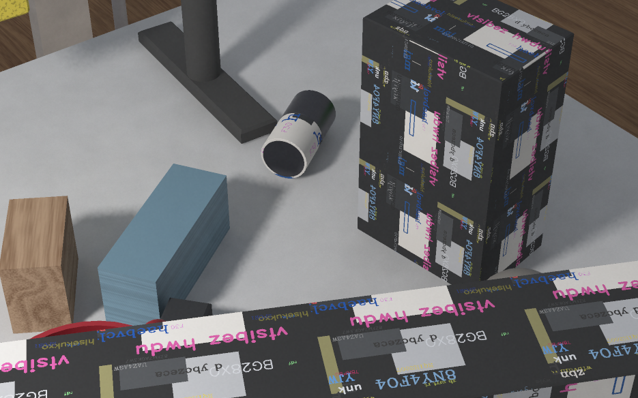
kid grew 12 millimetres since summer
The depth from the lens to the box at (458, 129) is 666 millimetres.
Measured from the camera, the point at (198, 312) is 686 millimetres away.
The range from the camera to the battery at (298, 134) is 805 millimetres.
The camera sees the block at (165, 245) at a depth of 701 millimetres.
